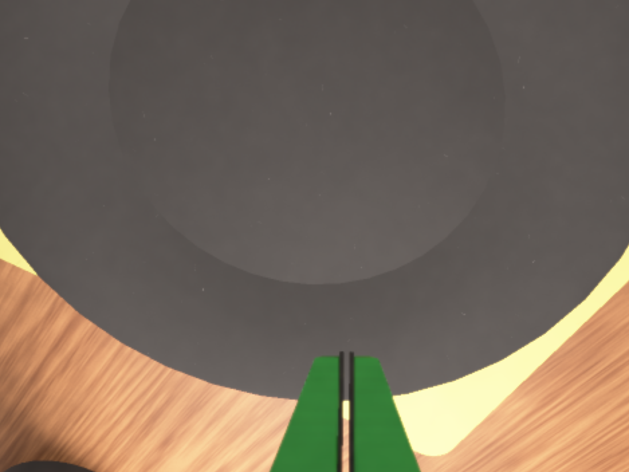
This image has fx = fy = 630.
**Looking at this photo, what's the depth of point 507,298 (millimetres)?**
roughly 258 mm

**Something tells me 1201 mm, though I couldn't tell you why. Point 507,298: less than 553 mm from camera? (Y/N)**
Y

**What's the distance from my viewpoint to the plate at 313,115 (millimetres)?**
roughly 237 mm

